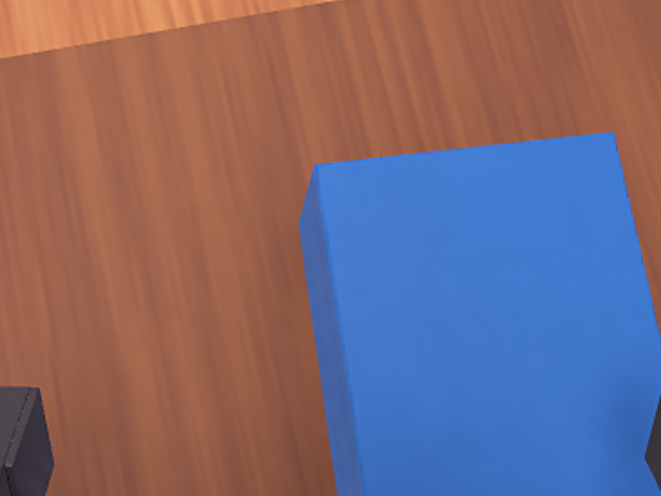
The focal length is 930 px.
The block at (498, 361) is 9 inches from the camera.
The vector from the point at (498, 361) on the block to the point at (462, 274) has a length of 1 inch.
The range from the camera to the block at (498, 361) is 9 inches.
